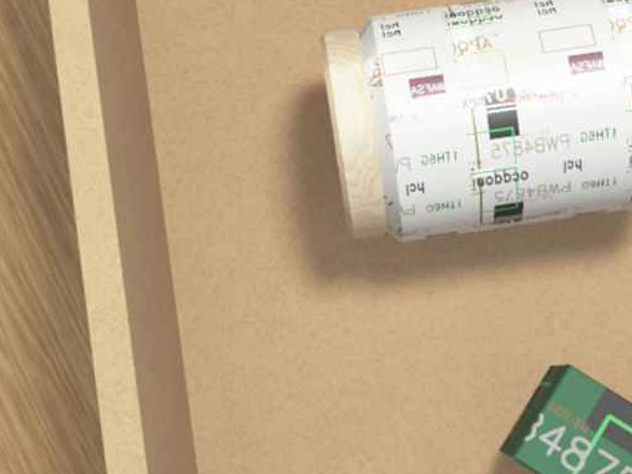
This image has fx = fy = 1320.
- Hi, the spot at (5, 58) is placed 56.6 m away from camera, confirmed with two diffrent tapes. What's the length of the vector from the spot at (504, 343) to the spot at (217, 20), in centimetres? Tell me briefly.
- approx 18.1 cm
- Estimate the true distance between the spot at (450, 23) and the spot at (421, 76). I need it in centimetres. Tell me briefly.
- I'd say 2.7 cm.
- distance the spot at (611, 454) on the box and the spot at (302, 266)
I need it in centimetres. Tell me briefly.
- About 14.8 cm.
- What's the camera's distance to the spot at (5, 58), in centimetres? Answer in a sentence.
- Roughly 56.6 cm. The 56.6 m figure must have the wrong number or unit.
